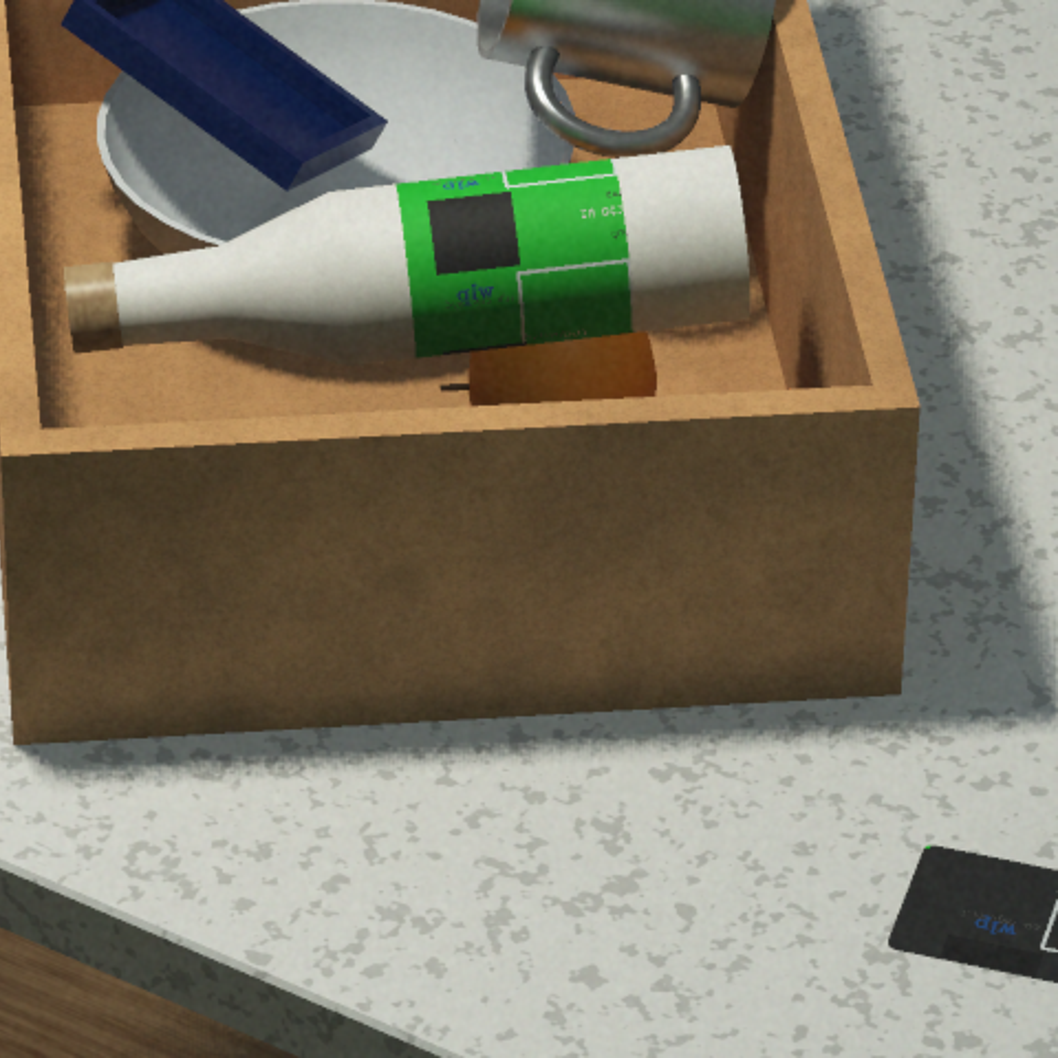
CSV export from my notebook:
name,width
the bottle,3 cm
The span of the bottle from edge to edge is 3 cm.
